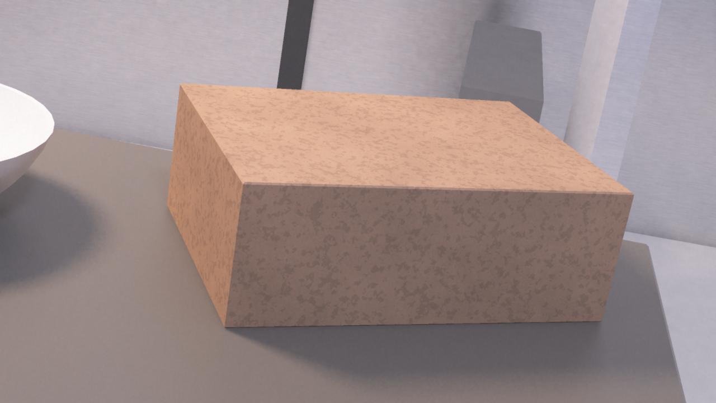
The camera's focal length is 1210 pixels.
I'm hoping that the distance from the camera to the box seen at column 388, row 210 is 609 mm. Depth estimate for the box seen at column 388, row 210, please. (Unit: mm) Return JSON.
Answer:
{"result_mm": 526}
